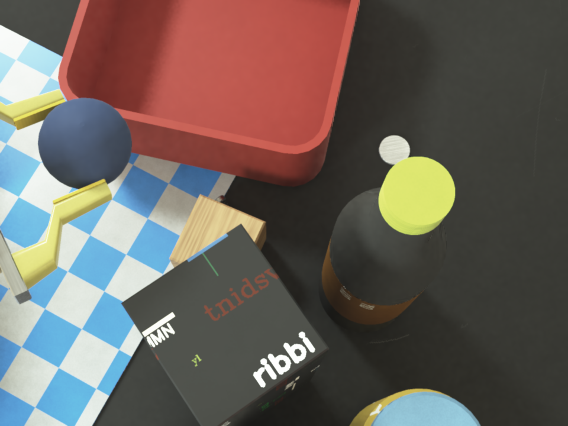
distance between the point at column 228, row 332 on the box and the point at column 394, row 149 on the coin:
266 millimeters
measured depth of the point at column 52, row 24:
629 millimeters
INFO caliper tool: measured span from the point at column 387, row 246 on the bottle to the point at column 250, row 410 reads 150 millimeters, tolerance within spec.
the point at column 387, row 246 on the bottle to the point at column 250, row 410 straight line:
150 millimeters
